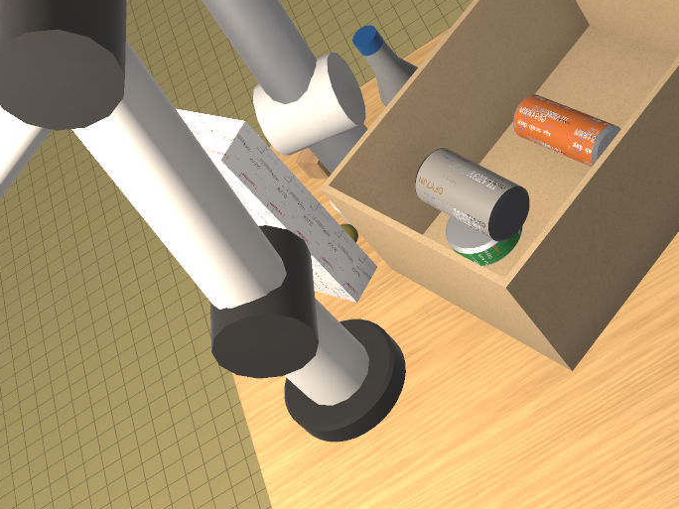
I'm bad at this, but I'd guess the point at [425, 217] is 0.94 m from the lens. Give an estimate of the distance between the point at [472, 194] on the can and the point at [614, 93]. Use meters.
About 0.246 m.
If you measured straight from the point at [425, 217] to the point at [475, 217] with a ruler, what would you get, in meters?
About 0.147 m.
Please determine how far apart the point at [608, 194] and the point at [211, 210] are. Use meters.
About 0.395 m.
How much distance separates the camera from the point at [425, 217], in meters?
About 1.677 m.
